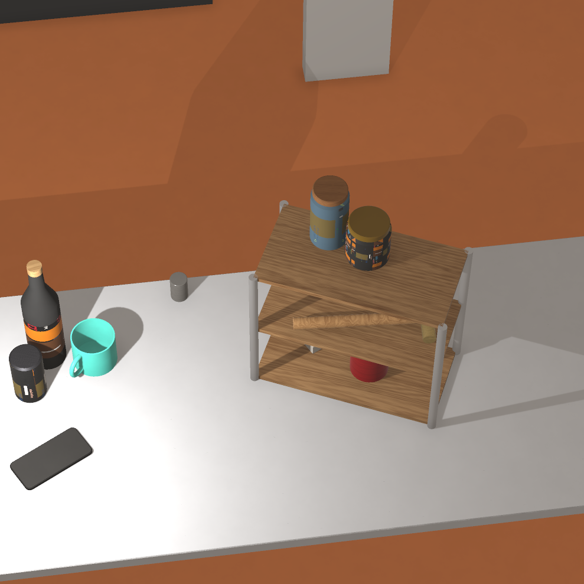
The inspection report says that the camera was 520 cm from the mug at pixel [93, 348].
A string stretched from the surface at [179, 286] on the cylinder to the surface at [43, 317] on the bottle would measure 41 cm.
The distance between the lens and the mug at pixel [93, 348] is 520 cm.
